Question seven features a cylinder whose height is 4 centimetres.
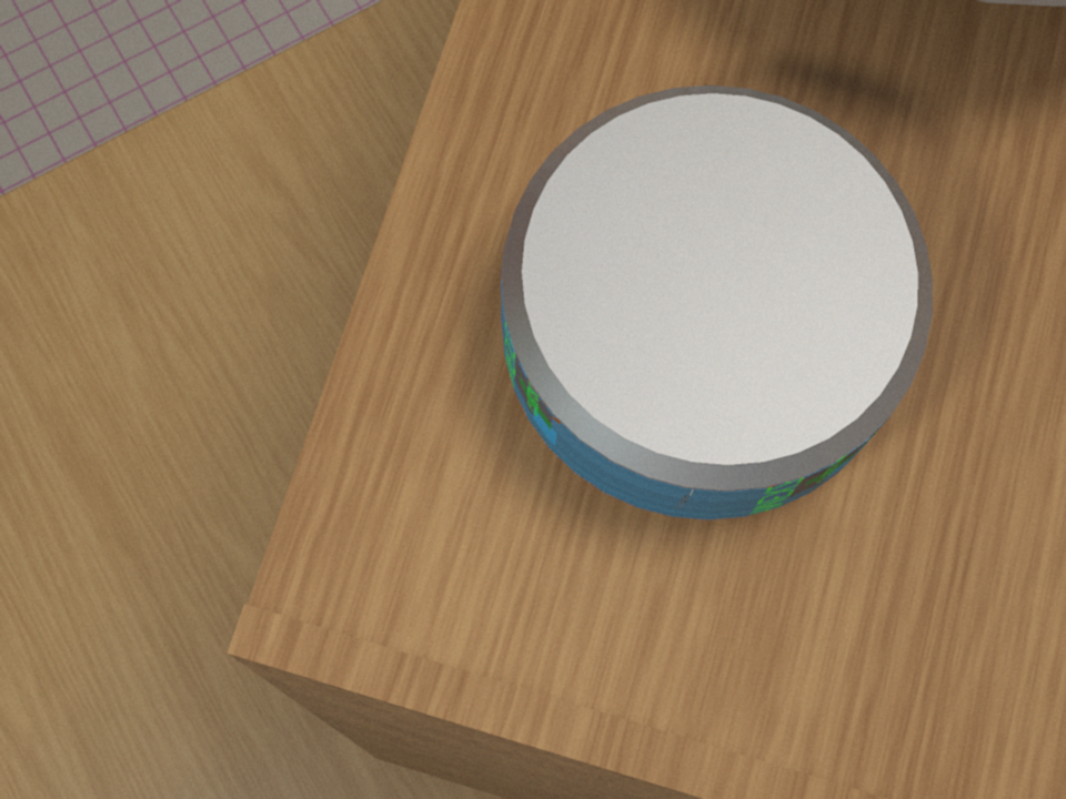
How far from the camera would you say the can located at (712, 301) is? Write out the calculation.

Actual span ≈ 8.4 cm
Edge pixels: (501, 302), (932, 302)
Span in the image = 932 − 501 = 431 px
Focal length ≈ 1540 px
Depth = focal length × actual span / span in the image = 1540 × 8.4 / 431 = 30.0 cm
